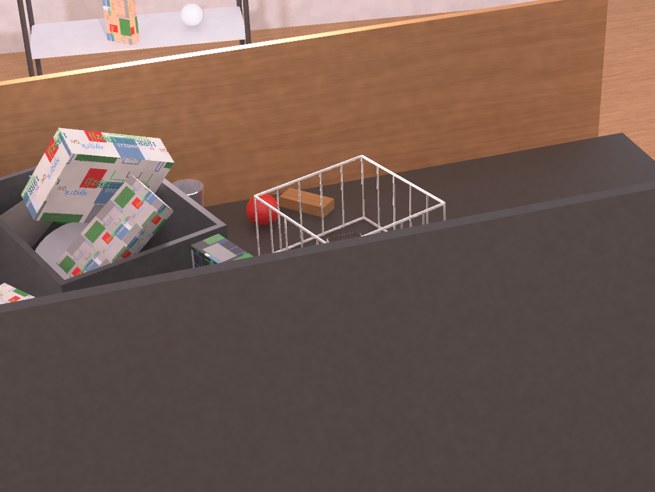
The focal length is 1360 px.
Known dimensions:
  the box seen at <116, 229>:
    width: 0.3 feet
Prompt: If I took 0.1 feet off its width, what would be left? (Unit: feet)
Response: 0.2

